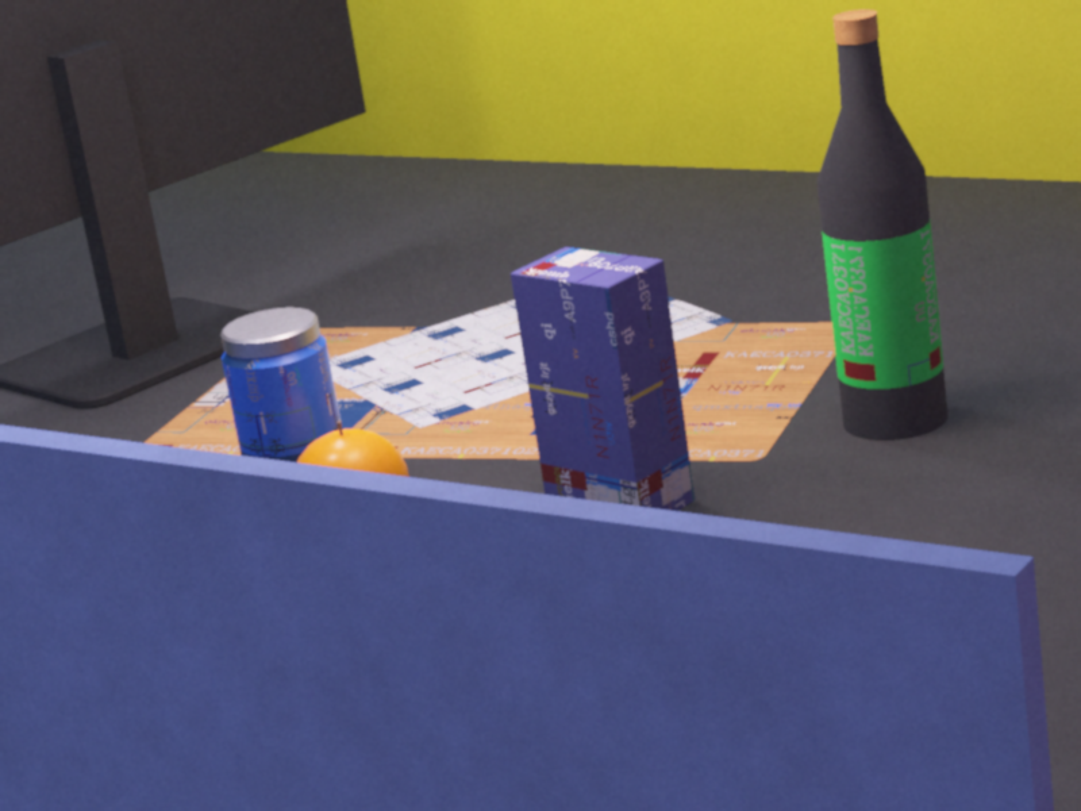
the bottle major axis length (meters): 0.31
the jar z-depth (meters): 1.76
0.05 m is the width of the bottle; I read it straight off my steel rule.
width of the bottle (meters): 0.05
